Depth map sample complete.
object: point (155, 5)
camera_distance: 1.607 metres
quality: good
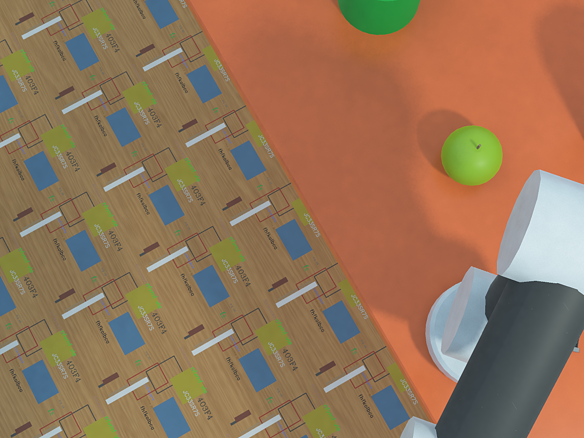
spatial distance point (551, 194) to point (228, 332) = 0.971 metres
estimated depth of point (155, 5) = 1.607 metres
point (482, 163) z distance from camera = 0.845 metres
